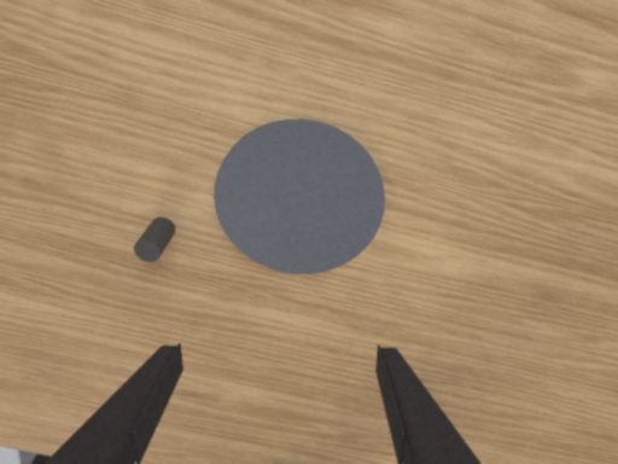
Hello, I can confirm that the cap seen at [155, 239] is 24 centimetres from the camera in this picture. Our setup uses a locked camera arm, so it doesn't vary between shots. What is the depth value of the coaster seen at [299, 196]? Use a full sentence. The distance between the lens and the coaster seen at [299, 196] is 24.4 centimetres.
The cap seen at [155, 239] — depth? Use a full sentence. The distance between the lens and the cap seen at [155, 239] is 24 centimetres.
